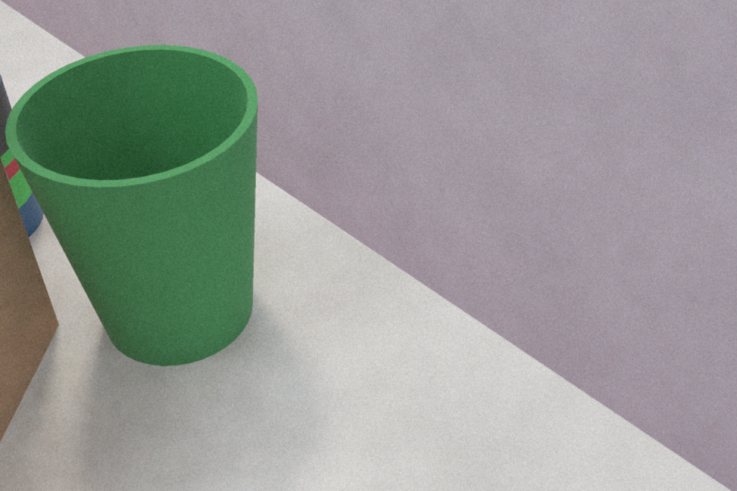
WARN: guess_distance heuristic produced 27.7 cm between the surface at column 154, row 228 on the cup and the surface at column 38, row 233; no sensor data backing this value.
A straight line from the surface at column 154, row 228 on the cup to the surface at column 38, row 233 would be 12.6 cm long.
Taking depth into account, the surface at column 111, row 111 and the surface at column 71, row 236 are 5.7 cm apart.
